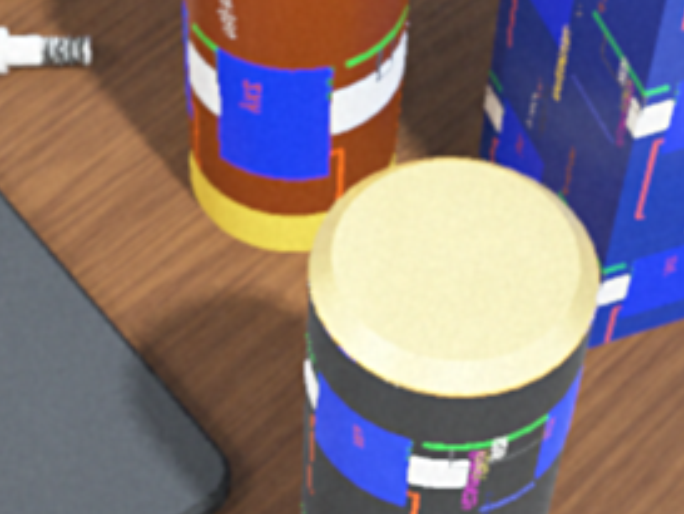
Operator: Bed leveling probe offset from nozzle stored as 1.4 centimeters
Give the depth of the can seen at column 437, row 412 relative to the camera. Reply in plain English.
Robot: Its depth is about 36.7 centimeters.
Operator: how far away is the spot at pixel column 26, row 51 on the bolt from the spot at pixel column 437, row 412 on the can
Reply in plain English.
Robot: About 24.1 centimeters apart.
